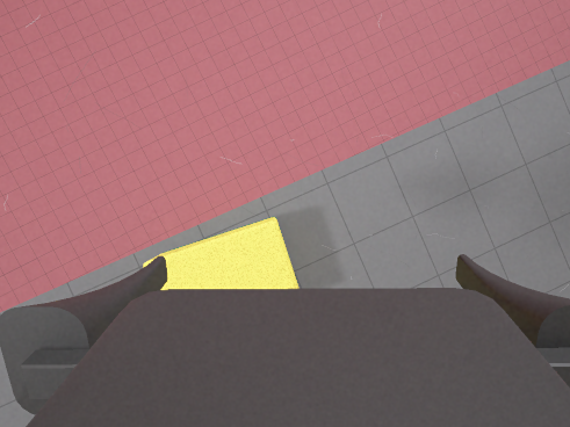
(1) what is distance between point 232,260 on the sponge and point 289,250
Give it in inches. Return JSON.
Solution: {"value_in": 2.2}
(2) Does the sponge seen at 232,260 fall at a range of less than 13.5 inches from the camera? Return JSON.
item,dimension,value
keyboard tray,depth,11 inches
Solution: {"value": true}
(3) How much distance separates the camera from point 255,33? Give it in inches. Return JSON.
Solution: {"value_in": 10.9}
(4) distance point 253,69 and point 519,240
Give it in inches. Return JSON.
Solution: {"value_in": 9.7}
